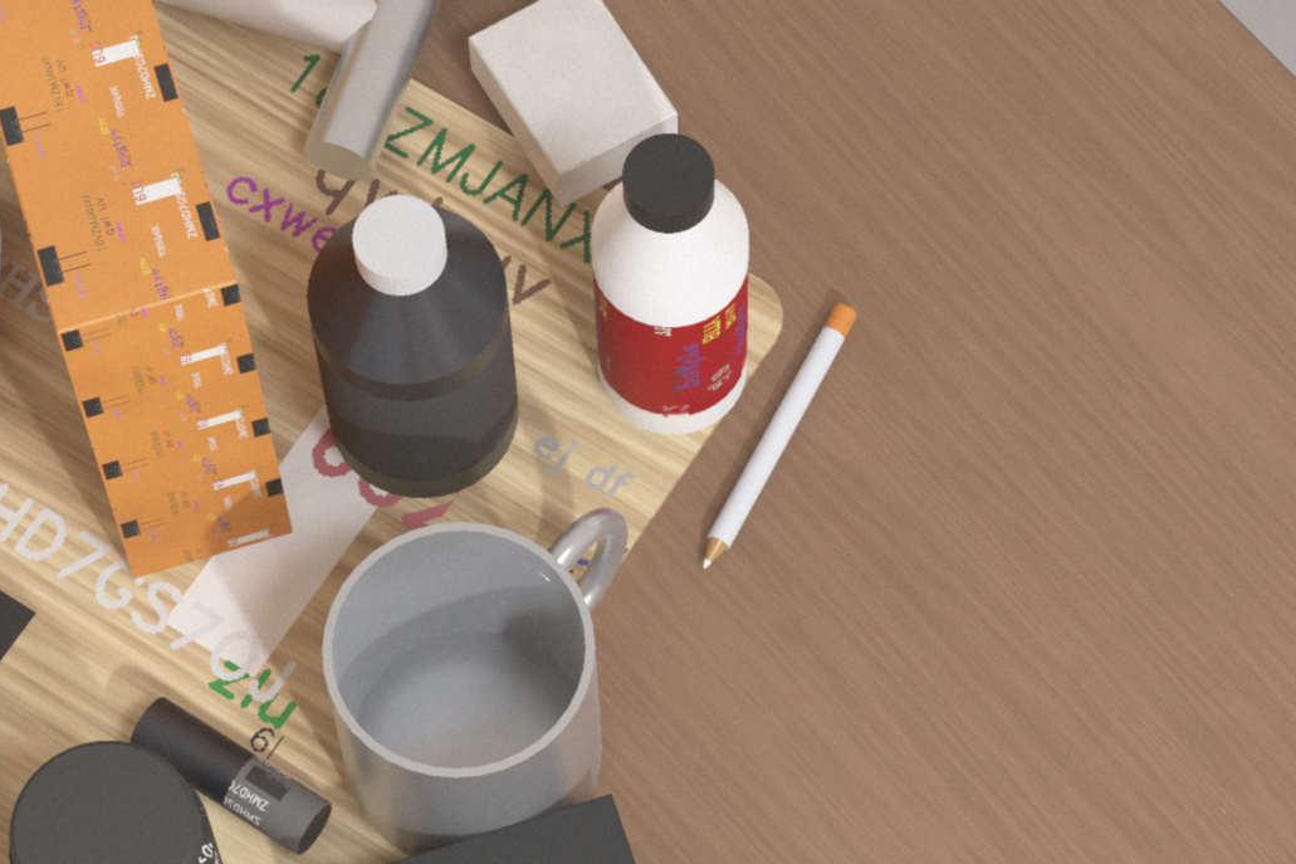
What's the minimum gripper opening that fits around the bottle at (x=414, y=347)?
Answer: roughly 6 cm
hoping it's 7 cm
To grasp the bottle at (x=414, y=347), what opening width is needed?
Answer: Around 6 cm across.
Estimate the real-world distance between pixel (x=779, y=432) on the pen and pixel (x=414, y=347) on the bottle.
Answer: My estimate is 16 cm.
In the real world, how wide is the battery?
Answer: Something like 2 cm.
